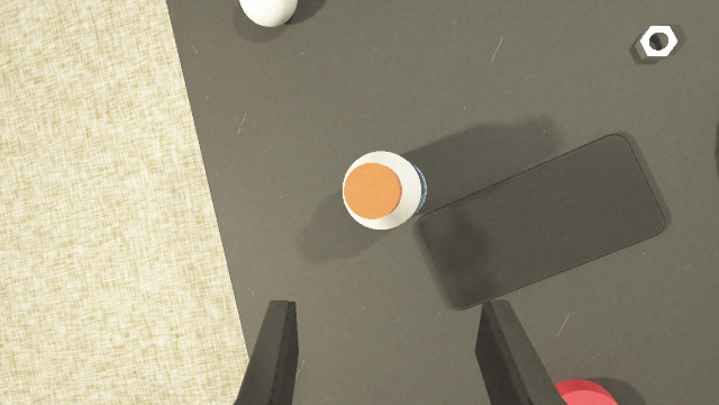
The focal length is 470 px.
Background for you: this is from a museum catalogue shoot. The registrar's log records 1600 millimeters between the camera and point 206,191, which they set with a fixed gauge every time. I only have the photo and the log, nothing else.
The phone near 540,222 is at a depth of 384 millimeters.
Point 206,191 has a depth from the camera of 1600 millimeters.
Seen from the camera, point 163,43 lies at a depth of 1613 millimeters.
